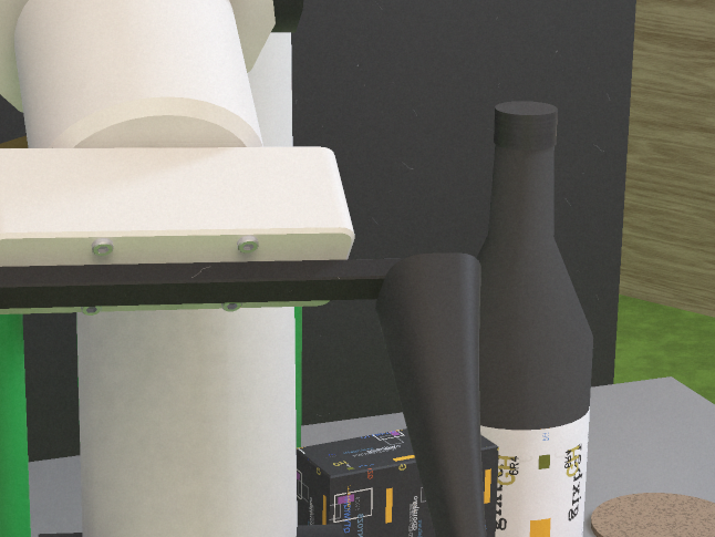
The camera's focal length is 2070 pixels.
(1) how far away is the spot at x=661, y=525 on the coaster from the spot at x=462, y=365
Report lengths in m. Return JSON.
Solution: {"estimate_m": 0.811}
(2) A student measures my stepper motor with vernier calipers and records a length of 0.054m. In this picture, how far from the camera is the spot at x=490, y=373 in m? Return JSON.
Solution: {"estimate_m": 1.002}
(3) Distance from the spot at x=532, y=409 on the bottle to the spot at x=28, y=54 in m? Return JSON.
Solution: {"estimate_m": 0.538}
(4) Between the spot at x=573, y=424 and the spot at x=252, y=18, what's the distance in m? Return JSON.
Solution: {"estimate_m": 0.519}
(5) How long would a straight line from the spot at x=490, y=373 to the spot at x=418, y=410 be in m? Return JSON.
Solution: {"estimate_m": 0.536}
